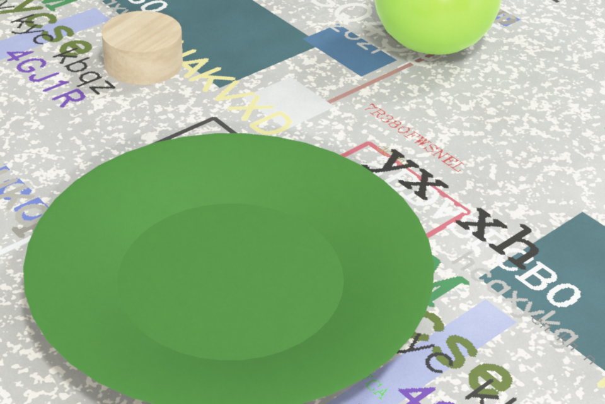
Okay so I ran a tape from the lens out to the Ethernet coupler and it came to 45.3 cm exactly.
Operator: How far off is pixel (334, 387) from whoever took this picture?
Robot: 40.3 cm
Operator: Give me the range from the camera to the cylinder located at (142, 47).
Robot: 57.1 cm
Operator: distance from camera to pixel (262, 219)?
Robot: 49.3 cm
